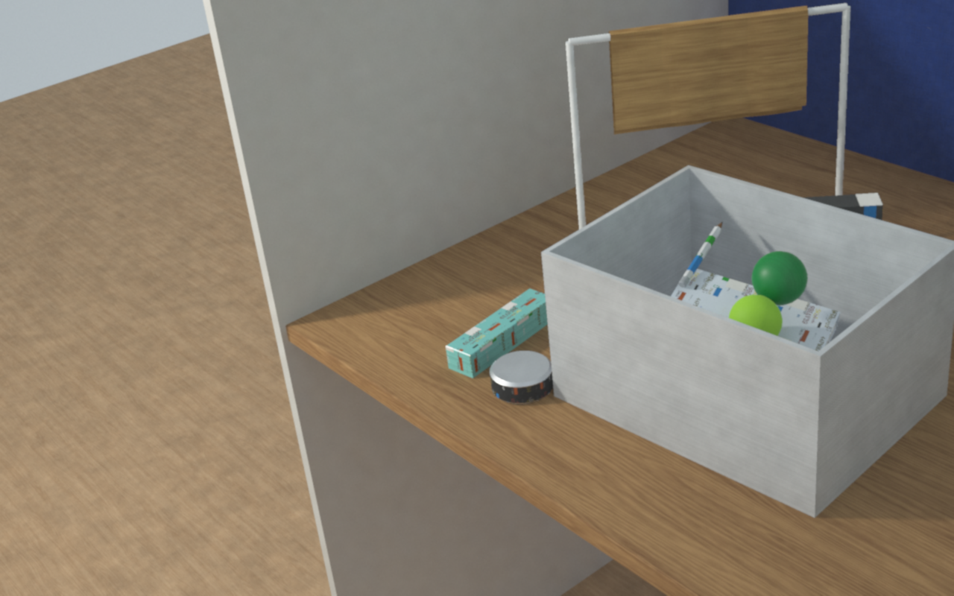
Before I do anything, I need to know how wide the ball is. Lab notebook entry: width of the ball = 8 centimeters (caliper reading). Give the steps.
True size = 8.0 cm (given)
No estimate is needed, so the answer is 8.0 cm.
